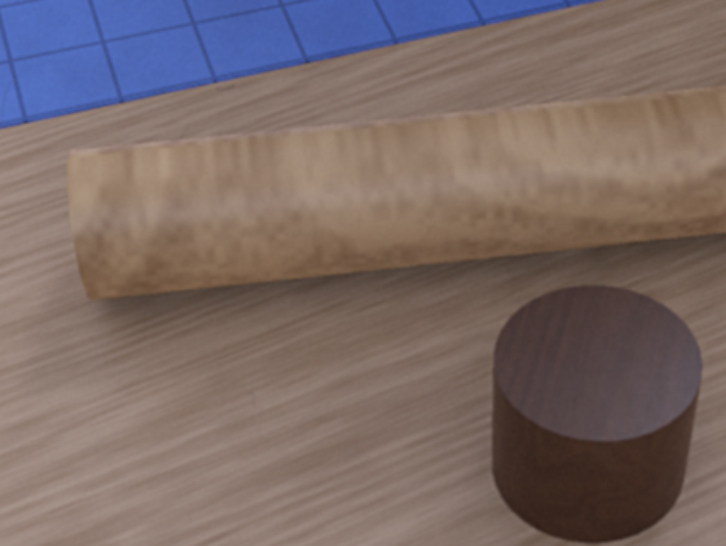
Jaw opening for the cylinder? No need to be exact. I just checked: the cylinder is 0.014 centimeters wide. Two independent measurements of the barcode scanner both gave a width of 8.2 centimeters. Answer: I think there's been a mix-up: it looks like 3 centimeters, not 0.014 centimeters.
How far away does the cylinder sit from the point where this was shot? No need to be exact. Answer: 22 centimeters.
